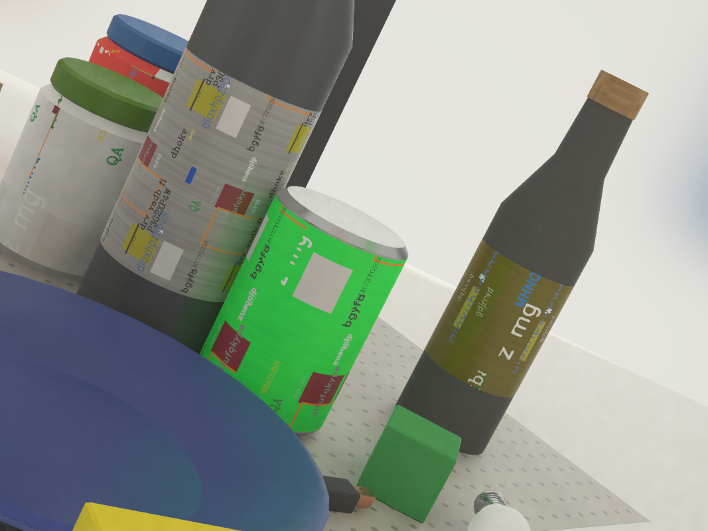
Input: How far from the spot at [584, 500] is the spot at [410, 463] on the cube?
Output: Just about 19.5 centimetres.
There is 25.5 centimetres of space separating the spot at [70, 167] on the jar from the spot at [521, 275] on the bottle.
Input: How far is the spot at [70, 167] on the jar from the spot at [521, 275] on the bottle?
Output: I get 25.5 centimetres.
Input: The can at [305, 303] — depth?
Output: The camera is 60.2 centimetres from the can at [305, 303].
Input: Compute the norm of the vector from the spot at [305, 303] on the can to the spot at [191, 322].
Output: I get 6.9 centimetres.
